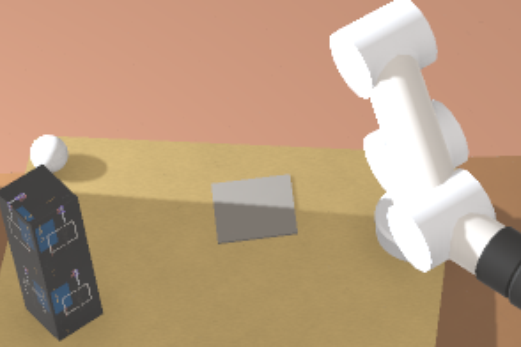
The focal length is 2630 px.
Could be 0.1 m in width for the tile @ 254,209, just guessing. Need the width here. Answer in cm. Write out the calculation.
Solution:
Depth: about 322.7 cm
Opposite edges: (216, 213), (293, 204)
Span in the image = sqrt((293 - 216)^2 + (213 - 204)^2) = 78 px
Real span = depth * span in the image / focal length = 322.7 * 78 / 2630 = 9.6 cm
